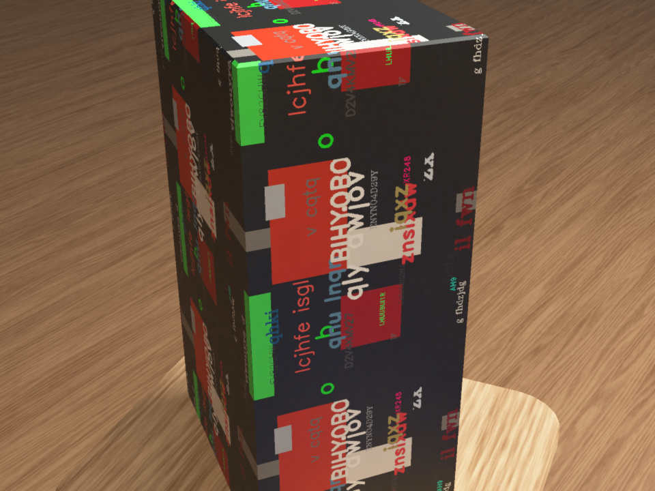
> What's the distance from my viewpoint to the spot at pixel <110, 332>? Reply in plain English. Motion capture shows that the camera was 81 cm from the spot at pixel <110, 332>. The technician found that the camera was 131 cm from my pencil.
Seen from the camera, the spot at pixel <110, 332> lies at a depth of 81 cm.
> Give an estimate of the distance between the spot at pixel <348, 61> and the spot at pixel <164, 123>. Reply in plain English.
The direct distance between the spot at pixel <348, 61> and the spot at pixel <164, 123> works out to 10 cm.
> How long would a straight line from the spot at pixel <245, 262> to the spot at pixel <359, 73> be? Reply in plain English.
The vector from the spot at pixel <245, 262> to the spot at pixel <359, 73> has a length of 6 cm.
